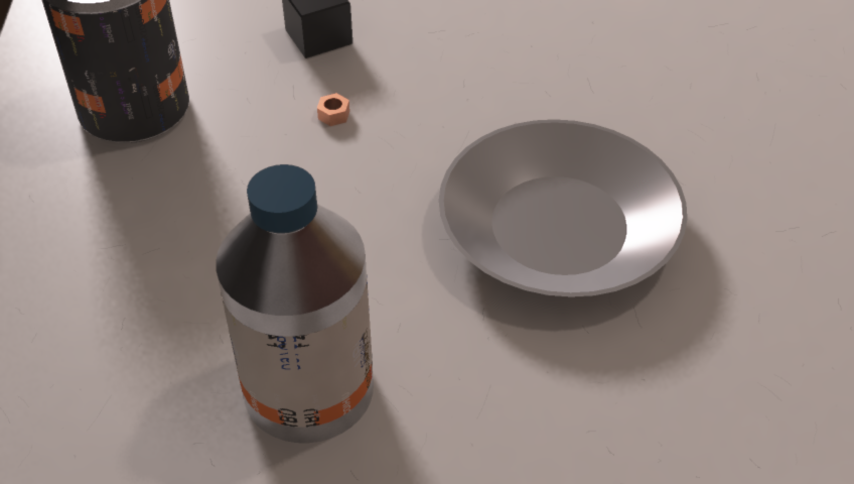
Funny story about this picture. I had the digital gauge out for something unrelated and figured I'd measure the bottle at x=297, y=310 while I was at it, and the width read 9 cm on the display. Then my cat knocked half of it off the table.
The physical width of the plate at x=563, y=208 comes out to 19 cm.
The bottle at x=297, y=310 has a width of 9 cm.
